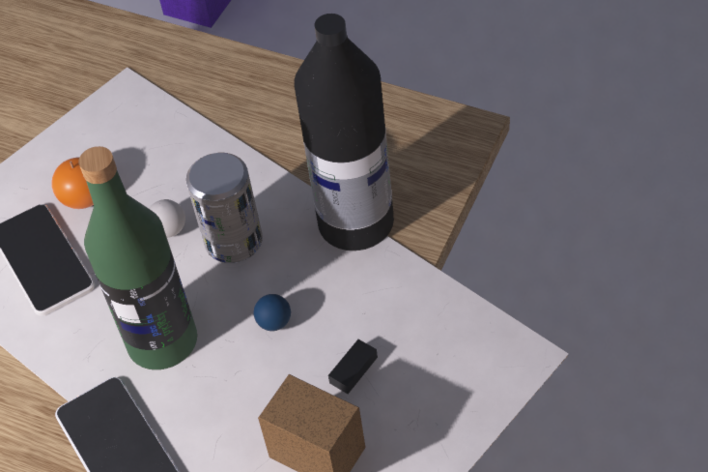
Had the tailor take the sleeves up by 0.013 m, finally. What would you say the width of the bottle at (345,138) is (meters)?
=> 0.08 m.
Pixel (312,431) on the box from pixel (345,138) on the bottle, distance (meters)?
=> 0.29 m.
